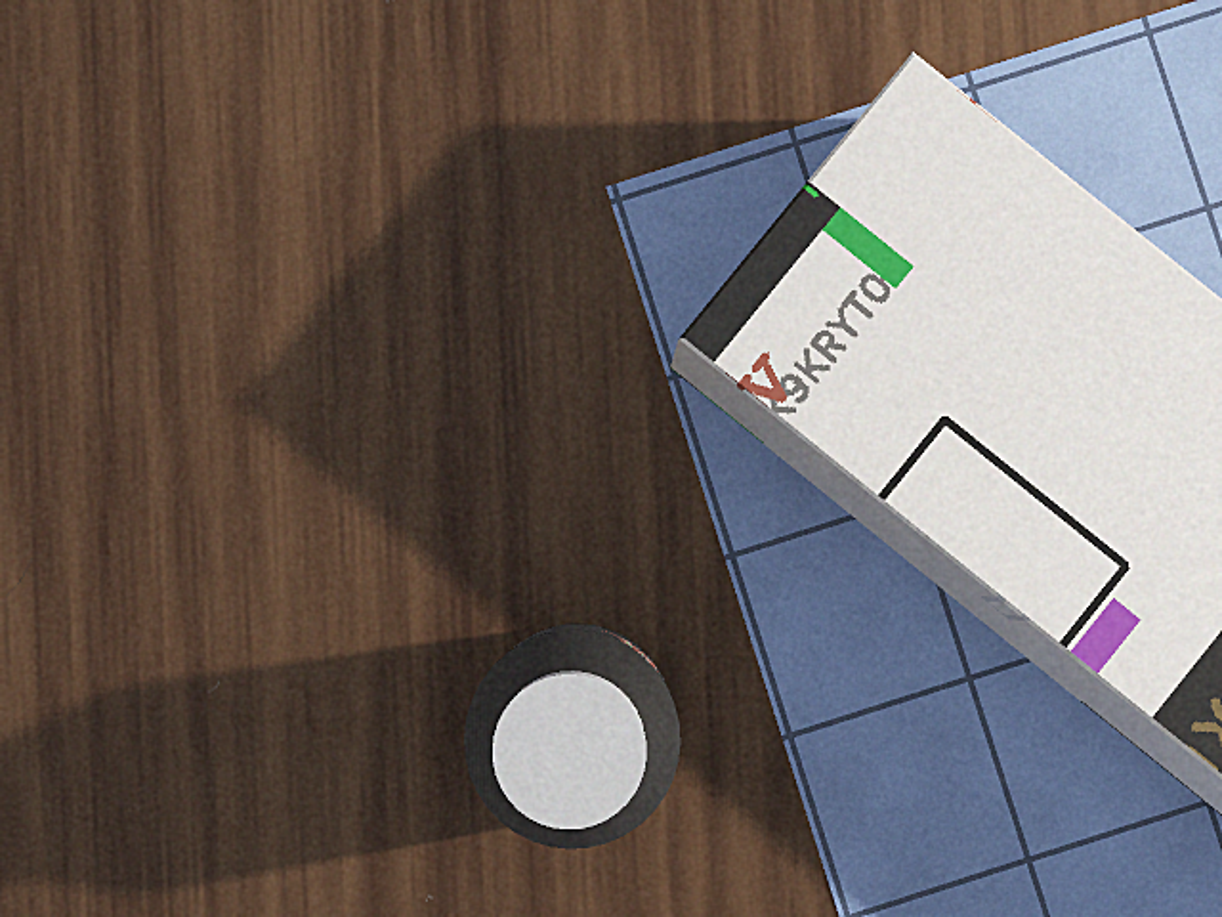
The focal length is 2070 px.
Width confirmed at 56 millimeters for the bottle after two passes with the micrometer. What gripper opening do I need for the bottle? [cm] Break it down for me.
Actual size ≈ 5.6 cm (from the question)
So the width is 5.6 cm.
